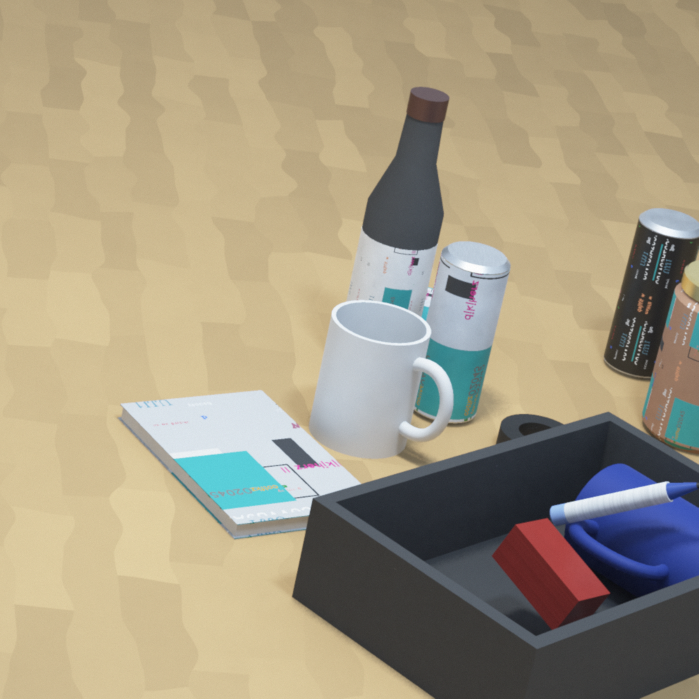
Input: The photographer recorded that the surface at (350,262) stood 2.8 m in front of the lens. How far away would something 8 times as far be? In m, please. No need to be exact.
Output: Going by the figure you gave, it's 22.4 m.
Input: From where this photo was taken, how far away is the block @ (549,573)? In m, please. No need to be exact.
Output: 2.1 m.
